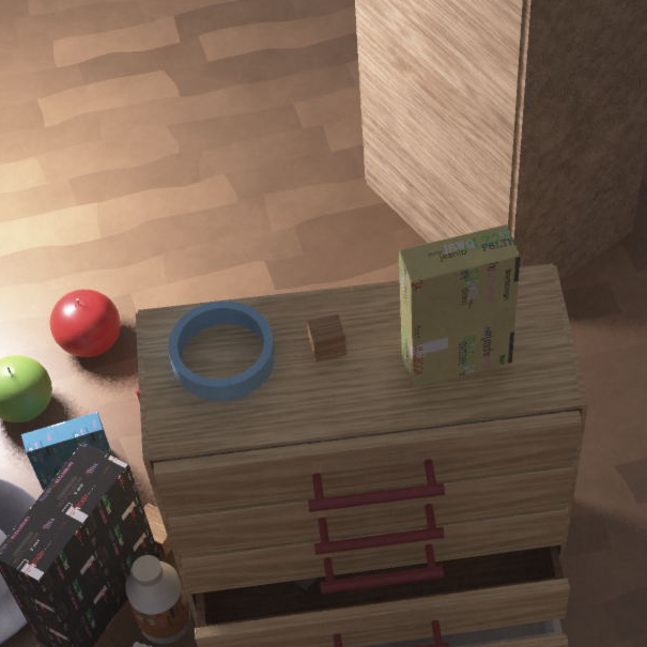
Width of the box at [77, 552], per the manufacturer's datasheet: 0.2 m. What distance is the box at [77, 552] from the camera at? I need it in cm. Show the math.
Actual span: about 20.0 cm (from the question)
Edge pixels: (27, 621), (133, 477)
Span in the image = sqrt((133 - 27)^2 + (621 - 477)^2) = 179 px
Focal length: about 1540 px
Distance = focal length * actual span / span in the image = 1540 * 20.0 / 179 = 172.1 cm
